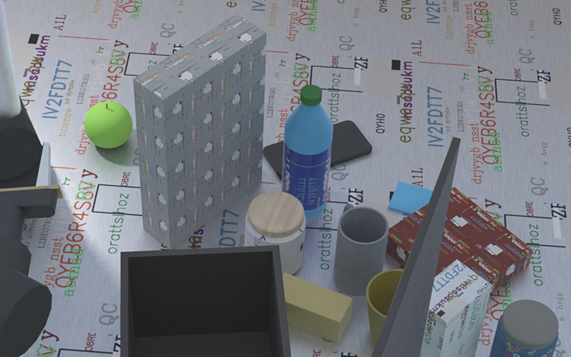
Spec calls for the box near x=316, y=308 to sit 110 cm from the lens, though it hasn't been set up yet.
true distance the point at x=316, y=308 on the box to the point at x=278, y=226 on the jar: 12 cm
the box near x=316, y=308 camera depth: 171 cm
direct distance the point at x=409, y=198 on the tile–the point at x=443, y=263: 16 cm
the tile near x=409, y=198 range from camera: 191 cm
